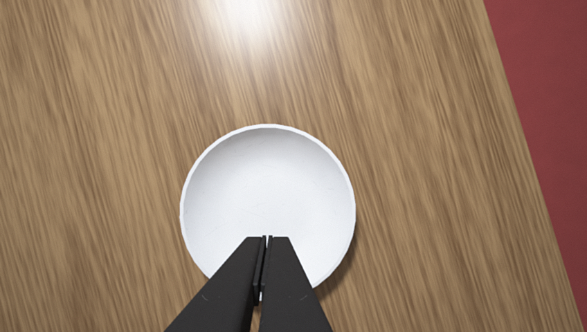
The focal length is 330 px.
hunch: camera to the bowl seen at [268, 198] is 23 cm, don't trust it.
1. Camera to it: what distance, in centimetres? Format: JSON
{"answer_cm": 31}
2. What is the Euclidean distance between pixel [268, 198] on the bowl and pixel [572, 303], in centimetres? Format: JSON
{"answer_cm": 30.2}
